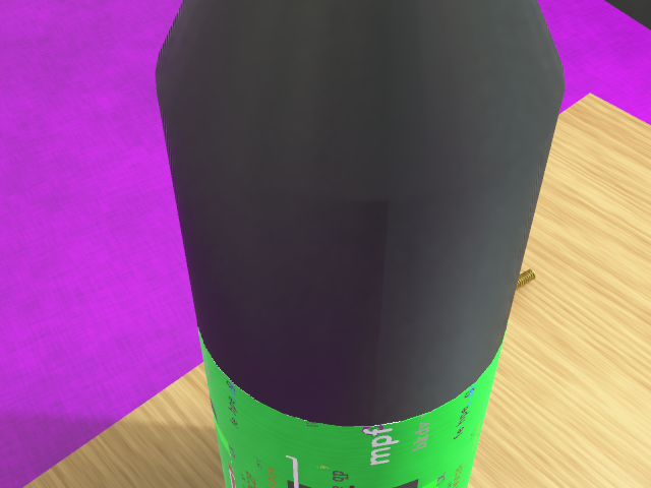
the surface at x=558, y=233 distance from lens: 475 millimeters
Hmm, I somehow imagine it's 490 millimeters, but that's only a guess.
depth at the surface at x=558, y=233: 475 millimeters
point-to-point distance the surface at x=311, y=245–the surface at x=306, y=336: 29 millimeters
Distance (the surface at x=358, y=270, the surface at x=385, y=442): 68 millimeters
